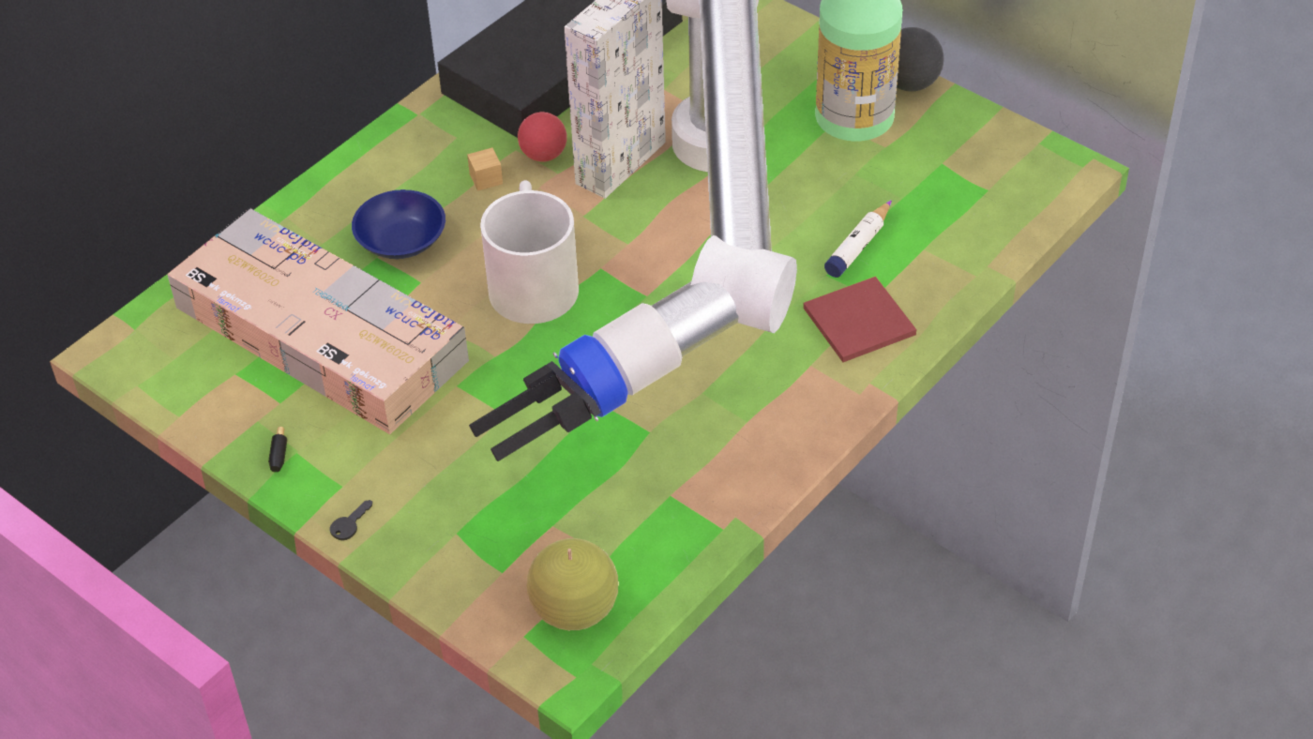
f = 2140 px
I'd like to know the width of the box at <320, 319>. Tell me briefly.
I'd estimate 10 centimetres.
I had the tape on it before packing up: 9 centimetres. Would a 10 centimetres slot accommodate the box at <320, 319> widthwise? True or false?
true
